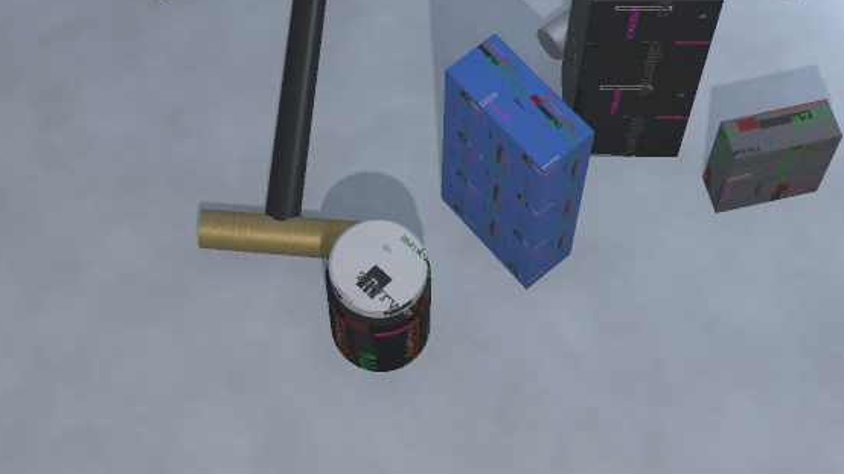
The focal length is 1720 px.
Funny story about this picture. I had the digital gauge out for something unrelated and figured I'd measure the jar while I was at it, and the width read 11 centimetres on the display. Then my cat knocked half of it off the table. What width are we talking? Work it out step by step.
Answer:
Physical span = 11.0 cm (given)
Answer: 11.0 cm
